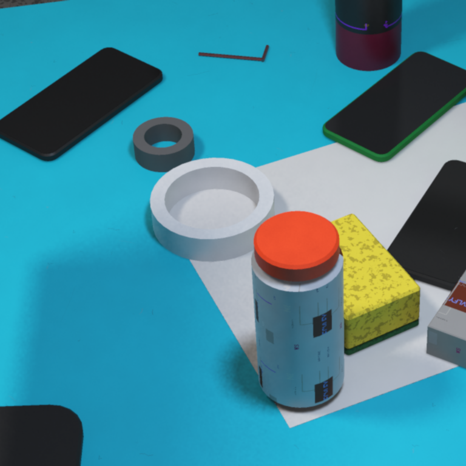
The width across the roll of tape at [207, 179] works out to 10 cm.
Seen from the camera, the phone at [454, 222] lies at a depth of 122 cm.
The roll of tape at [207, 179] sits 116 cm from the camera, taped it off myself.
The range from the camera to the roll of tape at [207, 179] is 116 cm.
